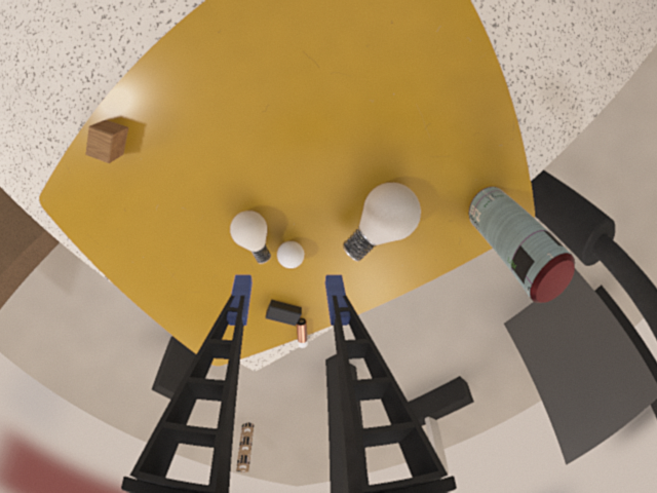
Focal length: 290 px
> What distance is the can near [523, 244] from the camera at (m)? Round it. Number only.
0.22
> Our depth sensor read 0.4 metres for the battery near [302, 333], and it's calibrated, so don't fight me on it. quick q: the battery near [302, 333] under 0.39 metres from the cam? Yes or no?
No
